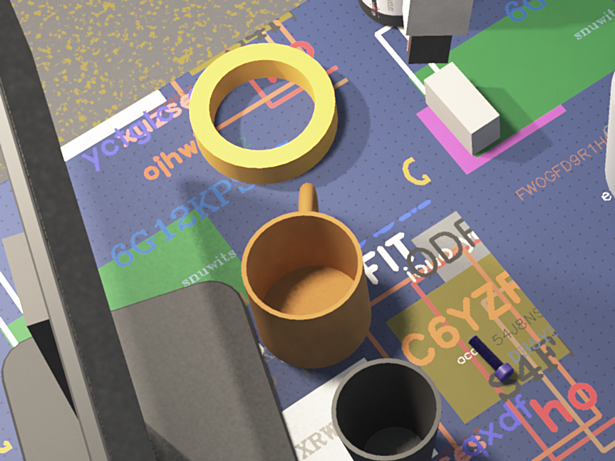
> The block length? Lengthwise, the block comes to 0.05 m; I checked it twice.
0.05 m
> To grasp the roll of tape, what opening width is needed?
0.08 m
